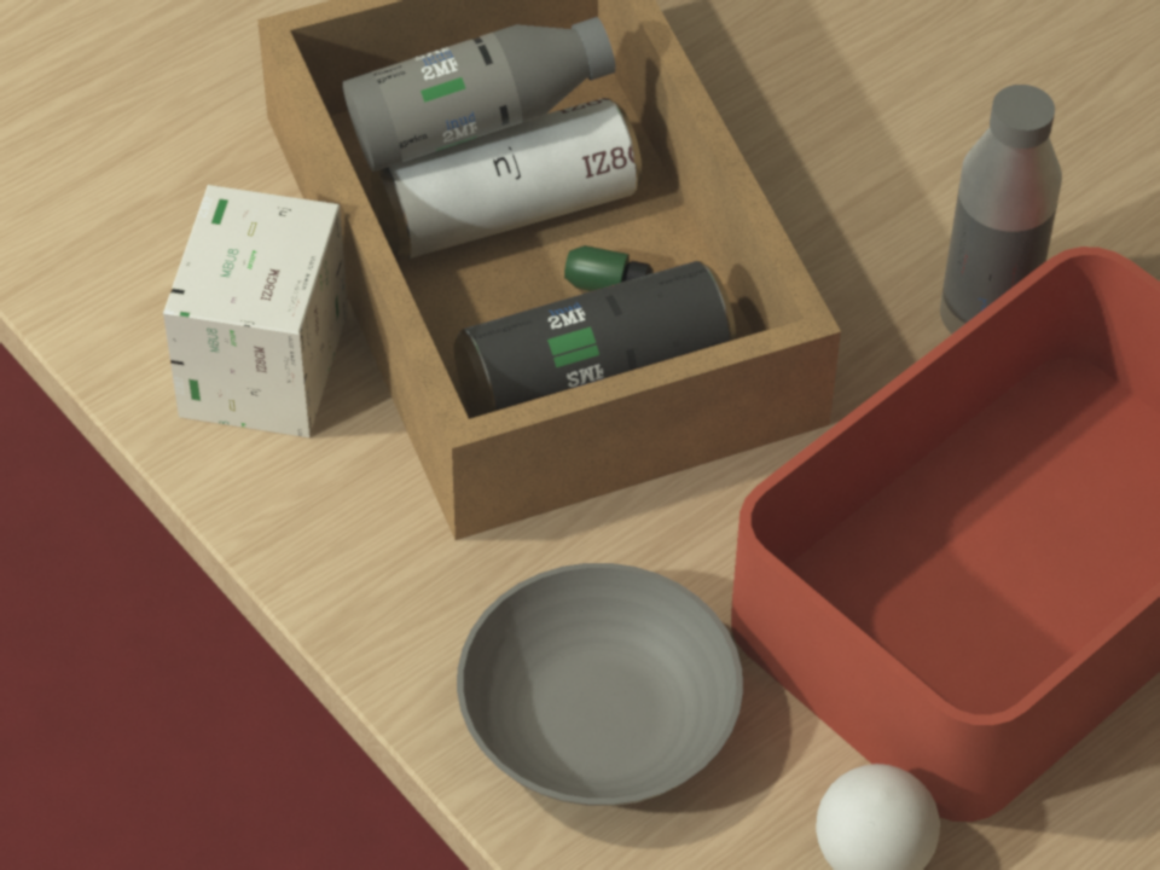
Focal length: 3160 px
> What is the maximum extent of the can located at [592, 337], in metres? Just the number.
0.14
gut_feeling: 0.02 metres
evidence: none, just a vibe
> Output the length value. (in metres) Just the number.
0.14
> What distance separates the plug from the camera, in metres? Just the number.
1.62
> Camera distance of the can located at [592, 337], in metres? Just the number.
1.55
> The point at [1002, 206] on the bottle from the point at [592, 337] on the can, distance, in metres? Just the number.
0.21
